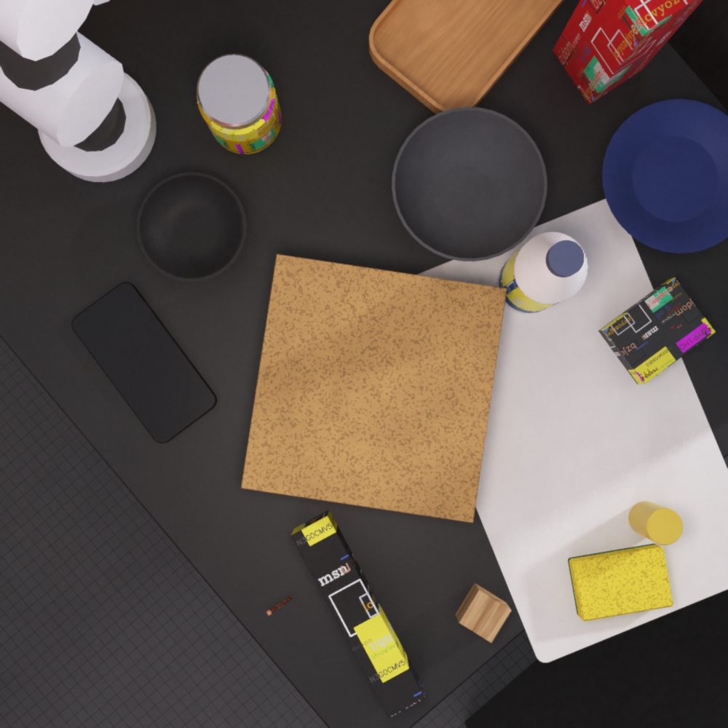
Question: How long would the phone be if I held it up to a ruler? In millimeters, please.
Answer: Roughly 159 mm at its longest.

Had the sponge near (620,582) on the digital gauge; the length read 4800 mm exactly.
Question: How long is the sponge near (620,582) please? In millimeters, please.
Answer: It looks closer to 96 mm, so I'd double-check that 4800 mm.

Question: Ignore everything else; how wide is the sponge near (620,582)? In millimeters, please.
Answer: Just about 64 mm.

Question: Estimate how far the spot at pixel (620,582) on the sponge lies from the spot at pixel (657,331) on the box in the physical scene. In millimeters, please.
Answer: It's about 253 mm.

